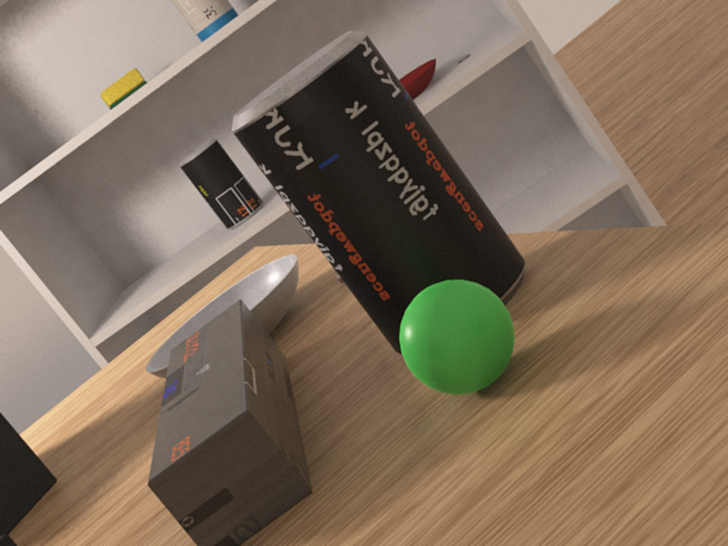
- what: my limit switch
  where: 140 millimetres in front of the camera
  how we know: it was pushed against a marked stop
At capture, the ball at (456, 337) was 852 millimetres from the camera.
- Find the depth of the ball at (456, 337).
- 852 millimetres
